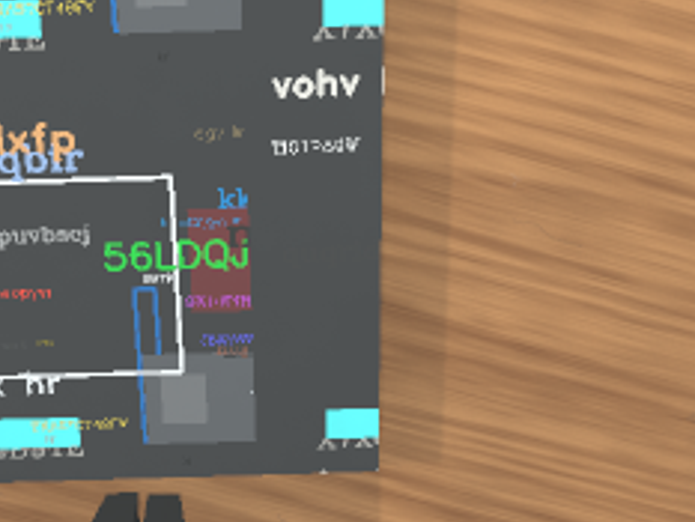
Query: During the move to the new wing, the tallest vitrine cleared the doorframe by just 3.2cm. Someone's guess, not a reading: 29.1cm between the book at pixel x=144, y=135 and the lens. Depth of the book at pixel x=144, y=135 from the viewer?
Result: 33.4cm
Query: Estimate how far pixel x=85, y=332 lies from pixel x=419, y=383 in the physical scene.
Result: 11.3cm
